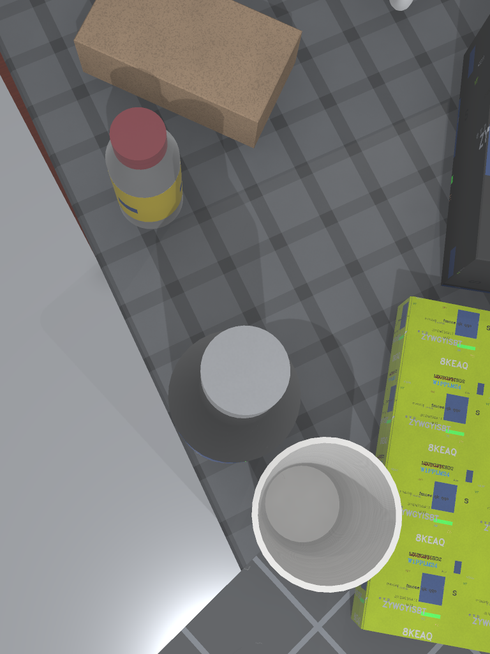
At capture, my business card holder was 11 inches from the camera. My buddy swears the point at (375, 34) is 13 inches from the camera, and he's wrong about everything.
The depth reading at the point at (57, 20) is 20.6 inches.
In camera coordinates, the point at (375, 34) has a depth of 21 inches.
